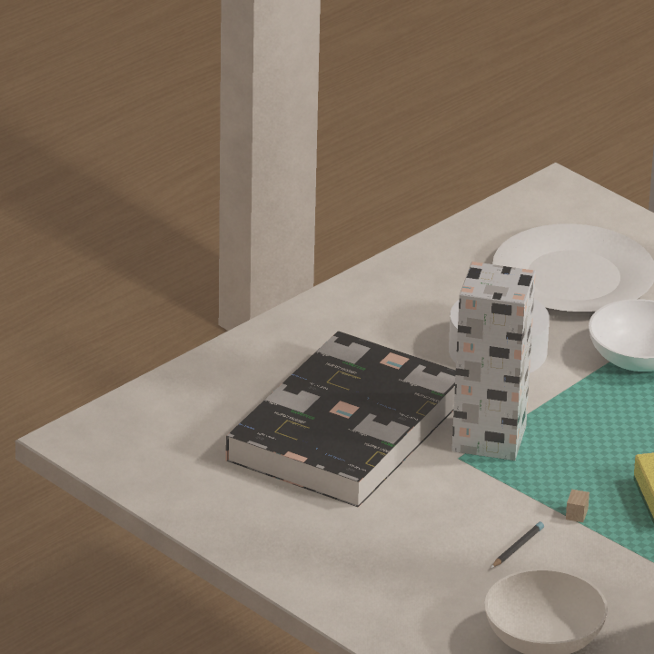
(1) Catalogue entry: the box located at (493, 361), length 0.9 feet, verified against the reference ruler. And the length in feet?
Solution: 0.9
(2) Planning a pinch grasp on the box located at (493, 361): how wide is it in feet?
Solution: 0.3
